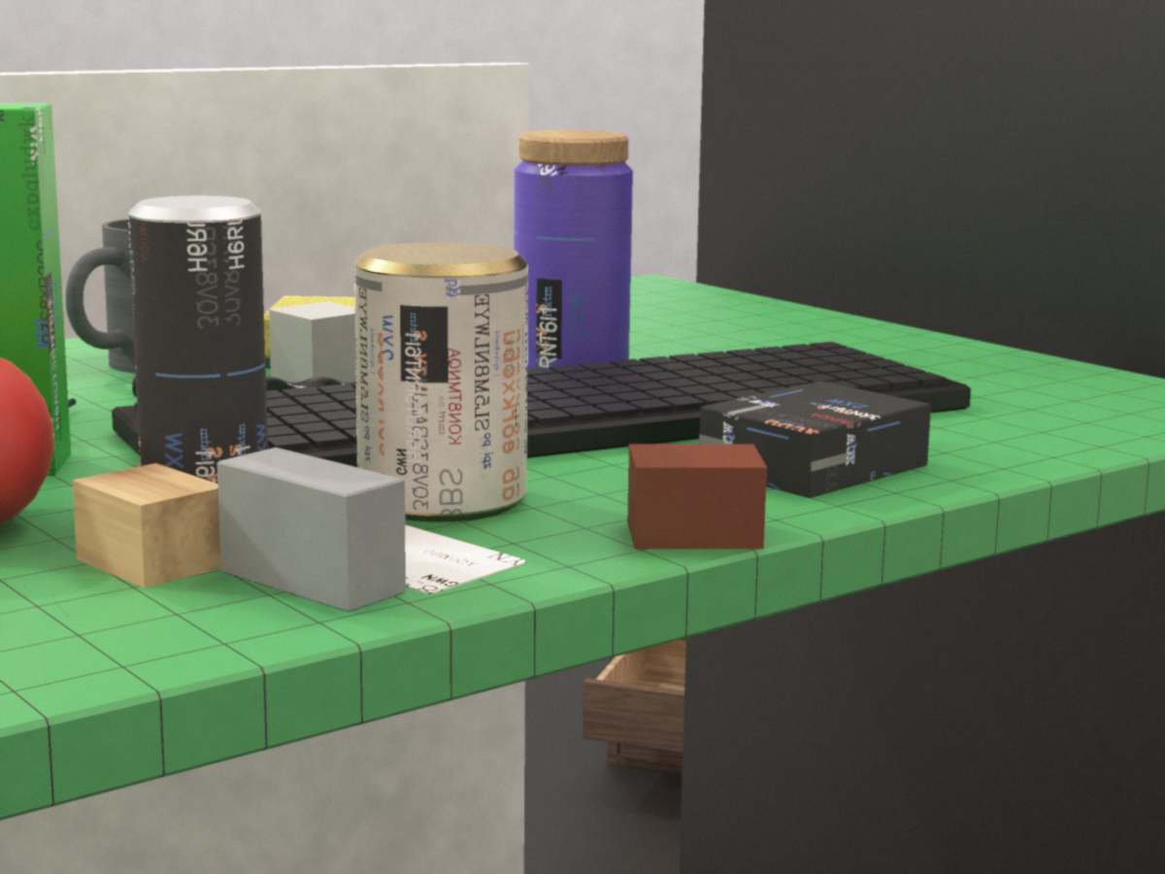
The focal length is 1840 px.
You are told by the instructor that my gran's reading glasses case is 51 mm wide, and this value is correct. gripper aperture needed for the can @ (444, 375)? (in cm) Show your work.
Distance ≈ 78.3 cm
Edges: (356, 382), (526, 382)
Apparent size = 526 - 356 = 170 px
Actual size = distance · apparent size / focal length = 78.3 · 170 / 1840 = 7.2 cm
